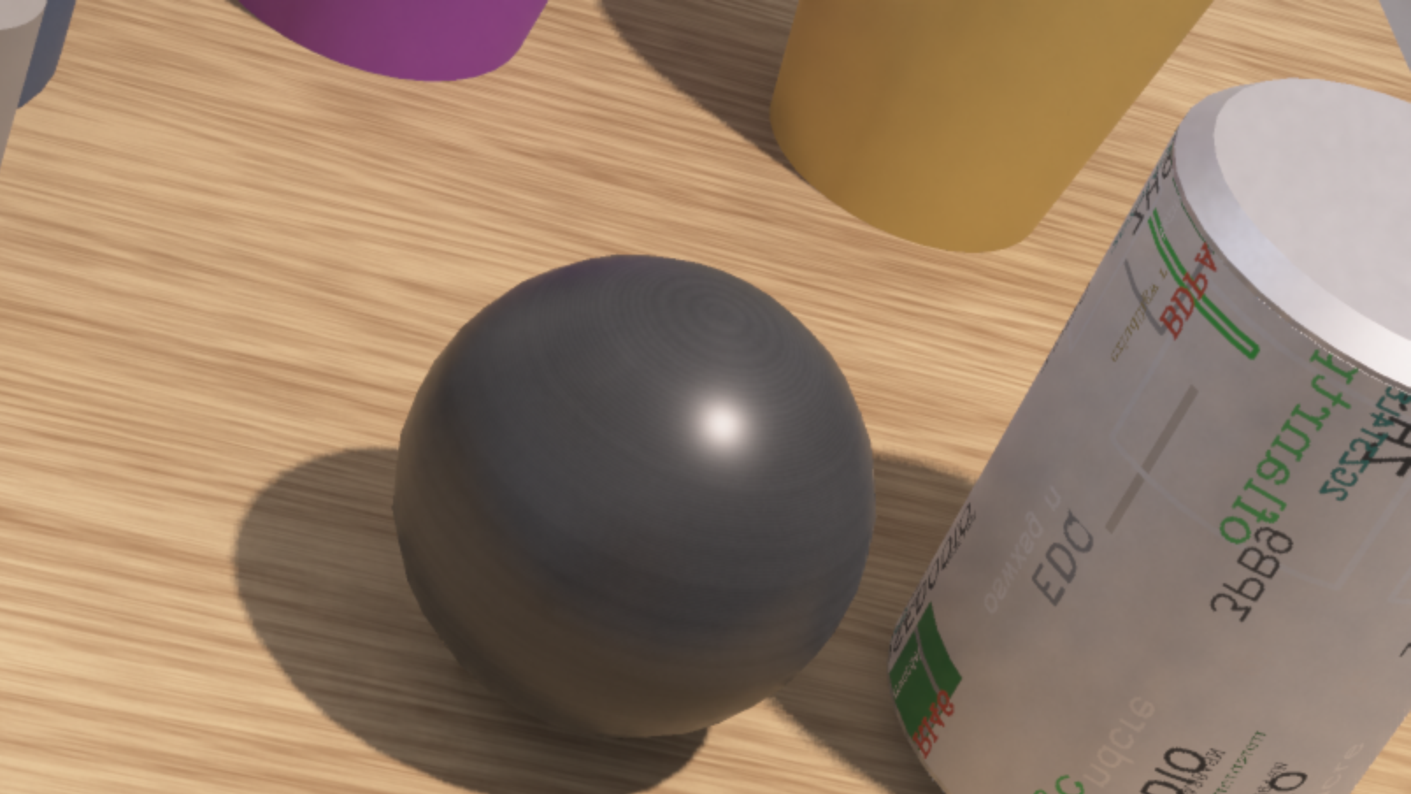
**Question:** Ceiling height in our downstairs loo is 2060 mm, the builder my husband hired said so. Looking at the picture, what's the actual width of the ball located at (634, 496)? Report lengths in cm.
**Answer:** 6.8 cm

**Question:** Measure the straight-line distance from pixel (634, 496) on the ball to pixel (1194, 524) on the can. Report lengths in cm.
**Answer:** 7.9 cm

